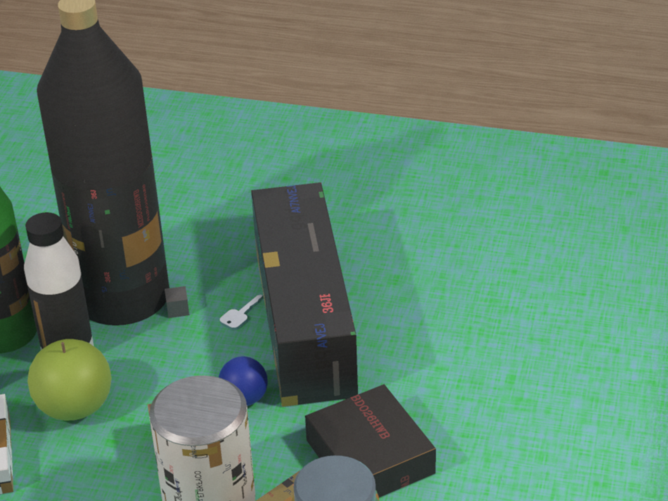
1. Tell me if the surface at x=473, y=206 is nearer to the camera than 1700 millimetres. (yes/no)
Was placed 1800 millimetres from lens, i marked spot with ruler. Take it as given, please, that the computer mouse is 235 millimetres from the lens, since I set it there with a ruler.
no
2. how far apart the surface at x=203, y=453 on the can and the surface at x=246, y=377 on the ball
180 millimetres
